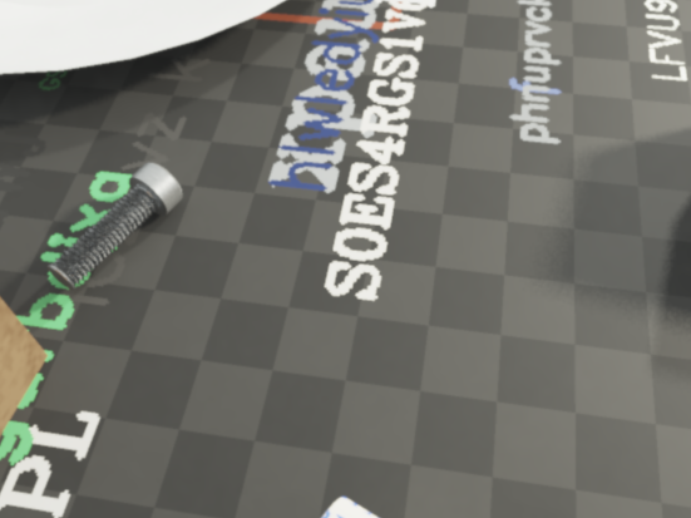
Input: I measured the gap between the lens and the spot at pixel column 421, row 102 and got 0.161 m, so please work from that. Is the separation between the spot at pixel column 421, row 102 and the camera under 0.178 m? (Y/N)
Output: Y
